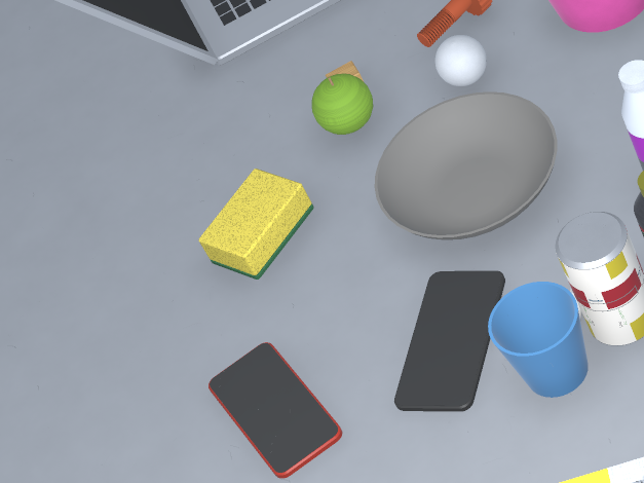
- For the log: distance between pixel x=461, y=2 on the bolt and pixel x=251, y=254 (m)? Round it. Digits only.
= 0.4
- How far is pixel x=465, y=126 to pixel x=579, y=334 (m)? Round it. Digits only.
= 0.4
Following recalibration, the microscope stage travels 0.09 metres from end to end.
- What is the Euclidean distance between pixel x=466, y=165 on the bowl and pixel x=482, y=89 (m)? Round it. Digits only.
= 0.1
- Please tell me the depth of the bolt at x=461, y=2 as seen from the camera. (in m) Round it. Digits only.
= 2.5
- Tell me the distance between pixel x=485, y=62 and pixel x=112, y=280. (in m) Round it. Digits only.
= 0.4
